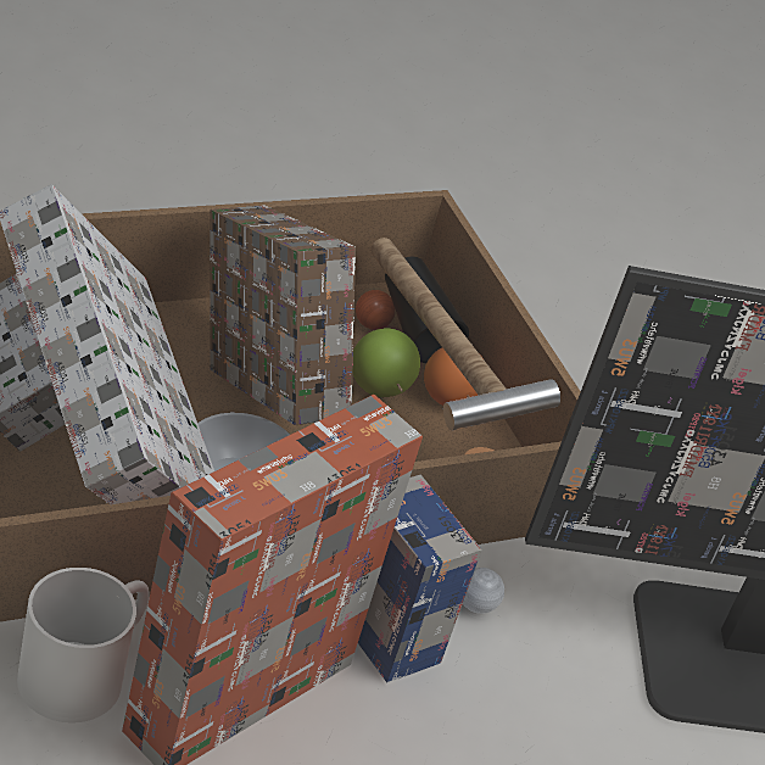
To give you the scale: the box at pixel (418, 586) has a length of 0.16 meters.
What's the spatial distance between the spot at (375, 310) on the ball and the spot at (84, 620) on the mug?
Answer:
Straight line: 0.52 meters.
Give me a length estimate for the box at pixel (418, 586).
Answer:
I'll go with the given 0.16 meters.
